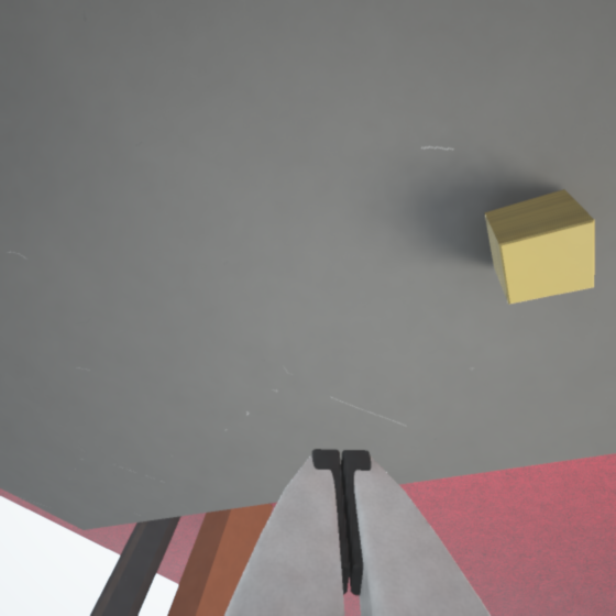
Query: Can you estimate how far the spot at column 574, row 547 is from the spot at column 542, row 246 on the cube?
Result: About 248.7 cm.
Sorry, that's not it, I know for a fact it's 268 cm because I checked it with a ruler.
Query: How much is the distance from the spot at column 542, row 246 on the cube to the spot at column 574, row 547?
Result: 268 cm.
